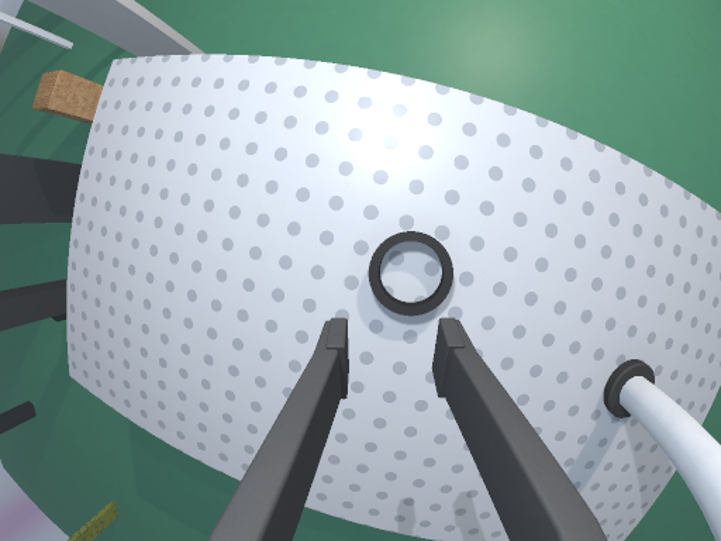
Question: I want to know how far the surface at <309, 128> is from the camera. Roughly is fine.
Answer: around 41 cm

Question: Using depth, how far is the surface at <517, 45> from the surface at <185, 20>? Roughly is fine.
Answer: around 160 cm

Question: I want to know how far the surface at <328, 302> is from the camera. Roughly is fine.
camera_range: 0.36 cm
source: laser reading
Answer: Roughly 43 cm. The 0.36 cm figure must have the wrong number or unit.

